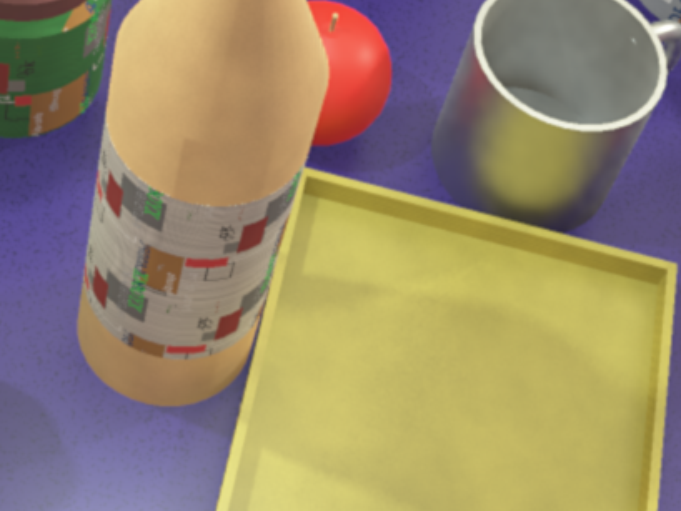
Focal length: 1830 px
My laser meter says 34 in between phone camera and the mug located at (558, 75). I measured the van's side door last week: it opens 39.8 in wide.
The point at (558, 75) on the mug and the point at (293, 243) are 6.3 in apart.
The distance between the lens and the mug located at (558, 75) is 34 in.
